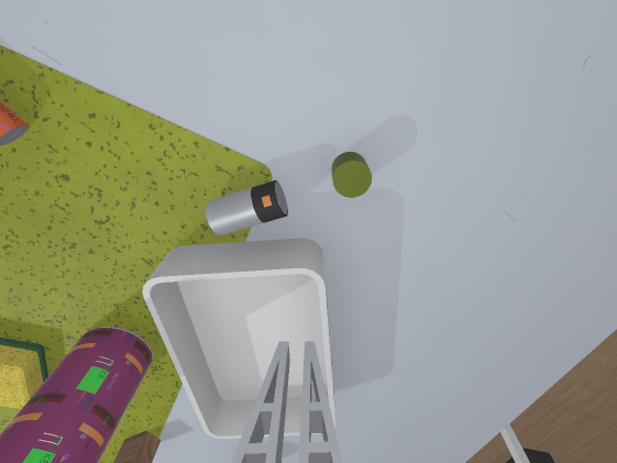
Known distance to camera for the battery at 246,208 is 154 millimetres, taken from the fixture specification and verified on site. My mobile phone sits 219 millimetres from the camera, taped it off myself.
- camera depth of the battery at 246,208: 154 millimetres
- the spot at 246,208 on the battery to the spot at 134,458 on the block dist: 264 millimetres
